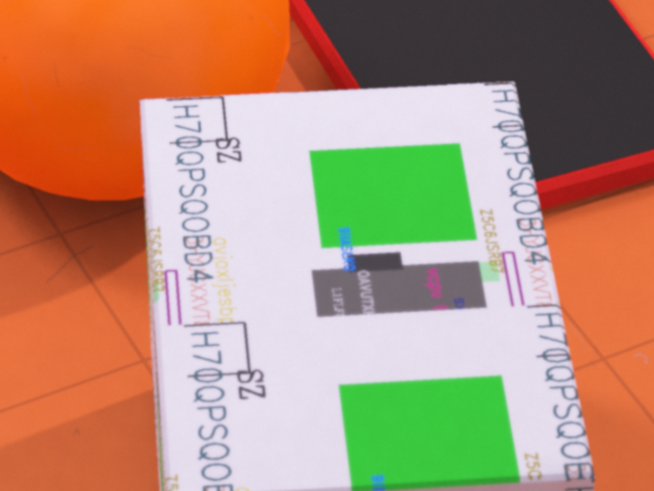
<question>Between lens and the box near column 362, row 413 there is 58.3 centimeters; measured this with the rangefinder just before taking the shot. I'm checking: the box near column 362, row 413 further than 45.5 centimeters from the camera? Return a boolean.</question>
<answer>true</answer>
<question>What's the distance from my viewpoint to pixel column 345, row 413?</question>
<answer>58.3 centimeters</answer>
